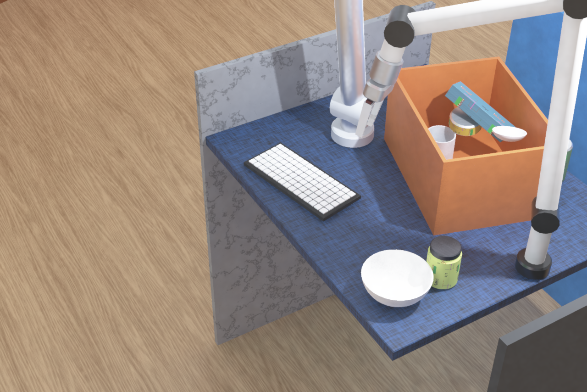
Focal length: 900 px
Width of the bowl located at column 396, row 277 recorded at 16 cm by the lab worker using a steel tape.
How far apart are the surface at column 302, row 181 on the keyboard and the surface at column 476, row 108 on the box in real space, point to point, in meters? 0.49 meters
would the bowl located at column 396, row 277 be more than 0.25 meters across nope
